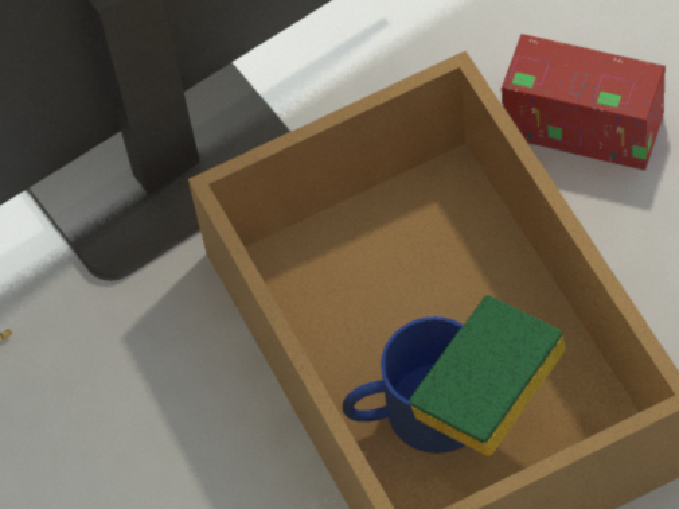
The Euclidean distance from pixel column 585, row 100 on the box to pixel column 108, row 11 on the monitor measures 0.43m.
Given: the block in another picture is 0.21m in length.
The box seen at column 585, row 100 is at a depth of 2.28m.
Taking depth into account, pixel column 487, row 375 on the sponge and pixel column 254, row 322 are 0.22m apart.
